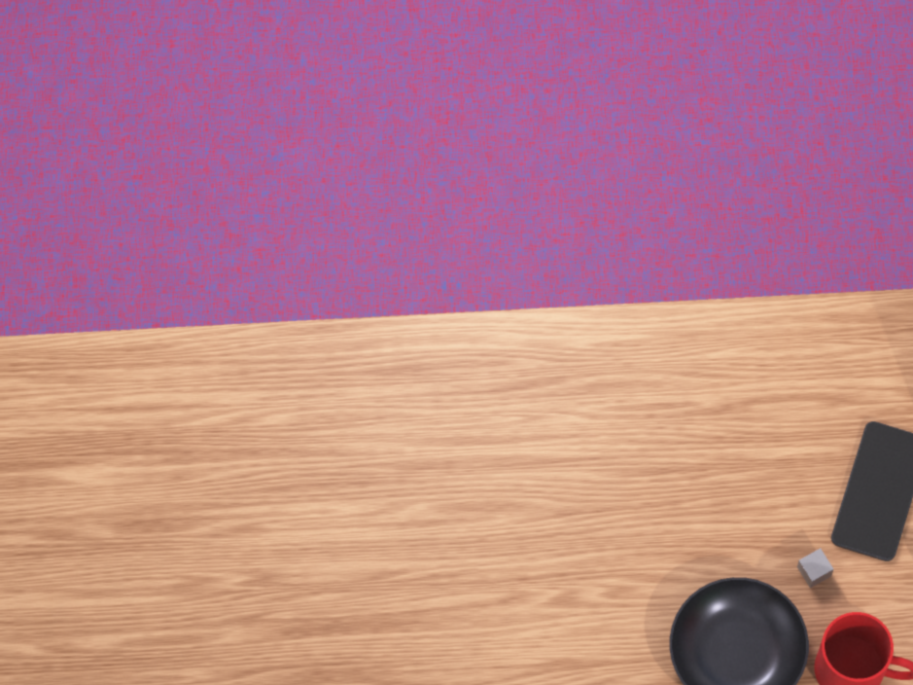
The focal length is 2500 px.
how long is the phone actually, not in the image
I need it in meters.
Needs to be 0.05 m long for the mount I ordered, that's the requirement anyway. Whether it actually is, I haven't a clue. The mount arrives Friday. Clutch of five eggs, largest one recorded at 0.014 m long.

about 0.16 m

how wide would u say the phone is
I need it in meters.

about 0.08 m

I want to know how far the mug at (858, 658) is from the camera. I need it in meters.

about 2.88 m

